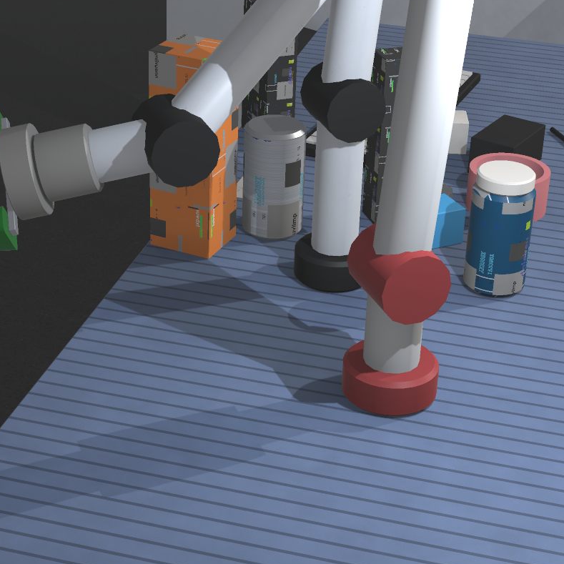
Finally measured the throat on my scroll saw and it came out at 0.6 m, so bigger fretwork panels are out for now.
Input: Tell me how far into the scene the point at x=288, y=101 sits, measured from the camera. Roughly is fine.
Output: Roughly 1.7 m
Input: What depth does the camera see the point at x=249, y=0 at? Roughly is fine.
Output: Roughly 1.7 m
